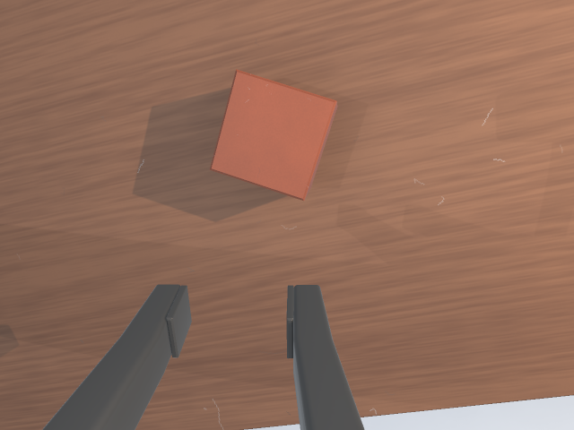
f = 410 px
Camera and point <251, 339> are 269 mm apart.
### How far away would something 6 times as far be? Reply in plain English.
It works out to 1614 mm.

